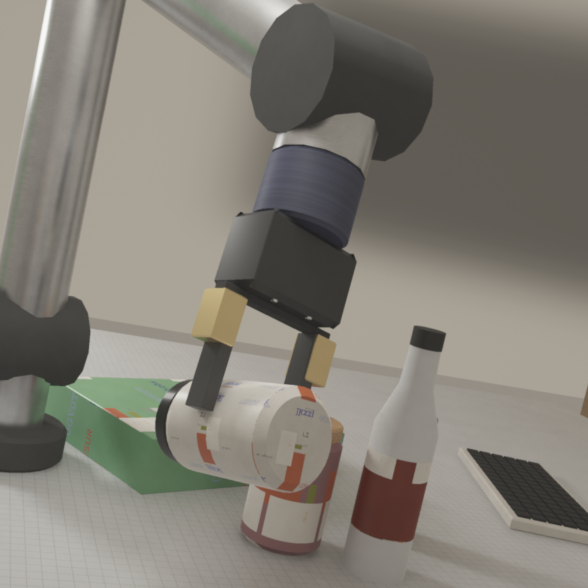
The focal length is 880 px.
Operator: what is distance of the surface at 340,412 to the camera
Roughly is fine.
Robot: Roughly 57 in.
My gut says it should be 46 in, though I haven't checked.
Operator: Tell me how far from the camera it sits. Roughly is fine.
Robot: Roughly 57 in.
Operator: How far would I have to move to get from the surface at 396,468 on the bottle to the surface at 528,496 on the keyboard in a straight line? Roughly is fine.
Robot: Roughly 16 in.
